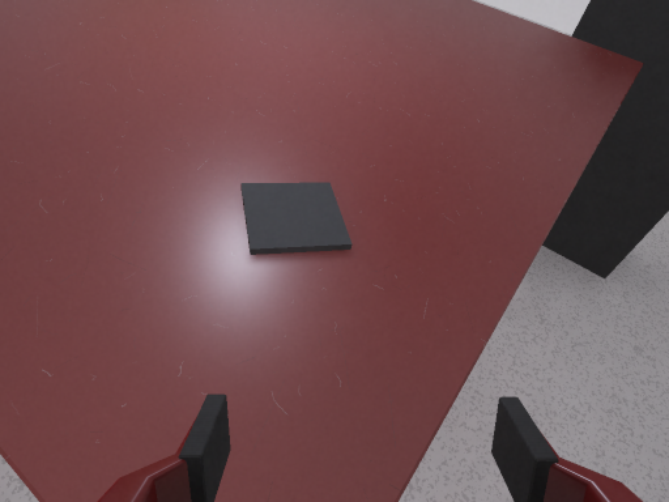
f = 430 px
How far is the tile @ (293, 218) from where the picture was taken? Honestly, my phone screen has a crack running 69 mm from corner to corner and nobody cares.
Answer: Roughly 373 mm
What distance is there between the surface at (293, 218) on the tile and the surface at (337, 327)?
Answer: Roughly 111 mm
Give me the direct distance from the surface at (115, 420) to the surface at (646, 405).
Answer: Roughly 1463 mm
